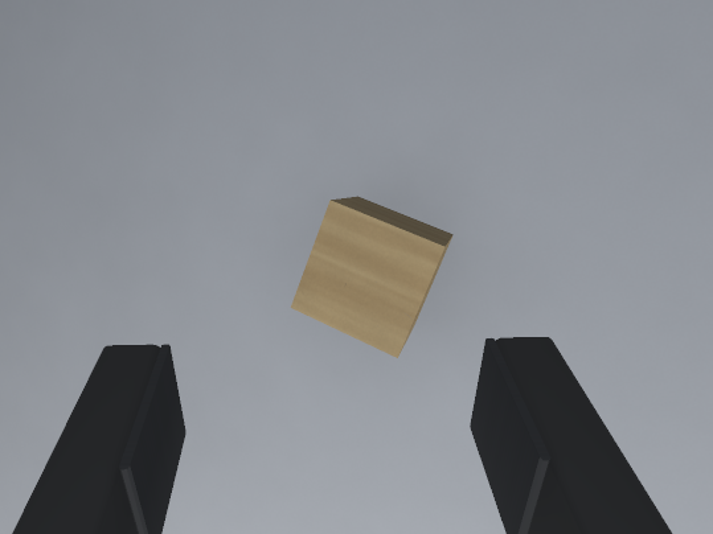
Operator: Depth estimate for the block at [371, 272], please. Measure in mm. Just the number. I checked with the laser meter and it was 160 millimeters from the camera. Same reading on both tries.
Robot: 160
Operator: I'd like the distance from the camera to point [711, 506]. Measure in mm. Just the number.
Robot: 184
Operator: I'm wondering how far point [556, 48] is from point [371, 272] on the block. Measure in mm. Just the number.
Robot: 92
